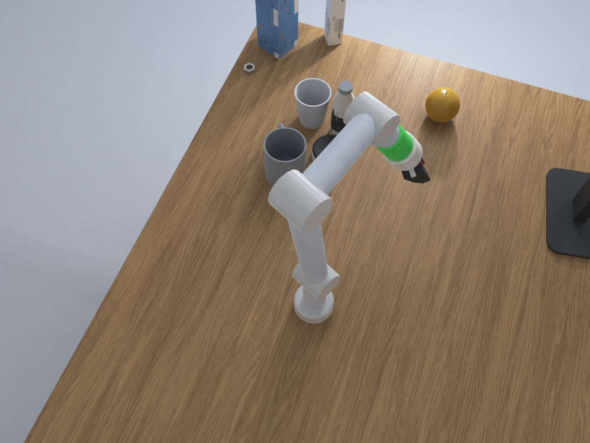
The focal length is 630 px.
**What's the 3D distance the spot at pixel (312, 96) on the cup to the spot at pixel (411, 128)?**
249 mm.

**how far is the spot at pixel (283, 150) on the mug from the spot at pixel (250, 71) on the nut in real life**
266 mm.

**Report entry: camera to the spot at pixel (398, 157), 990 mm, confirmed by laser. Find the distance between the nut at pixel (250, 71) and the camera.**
1443 mm.

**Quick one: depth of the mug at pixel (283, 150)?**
1319 mm.

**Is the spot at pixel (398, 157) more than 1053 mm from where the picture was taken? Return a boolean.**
False

